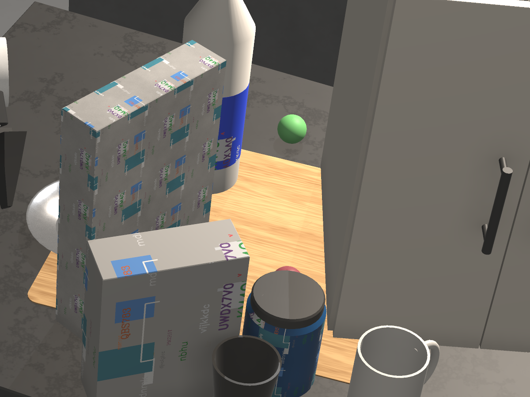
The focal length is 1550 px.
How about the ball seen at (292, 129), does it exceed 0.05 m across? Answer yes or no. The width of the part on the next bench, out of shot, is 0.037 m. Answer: no
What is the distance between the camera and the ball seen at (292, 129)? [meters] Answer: 2.09 m
